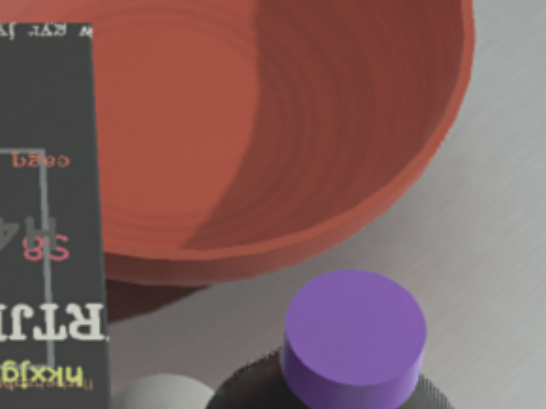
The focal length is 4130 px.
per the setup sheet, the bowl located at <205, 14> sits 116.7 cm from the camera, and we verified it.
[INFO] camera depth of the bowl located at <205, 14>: 116.7 cm
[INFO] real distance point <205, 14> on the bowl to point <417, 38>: 6.6 cm
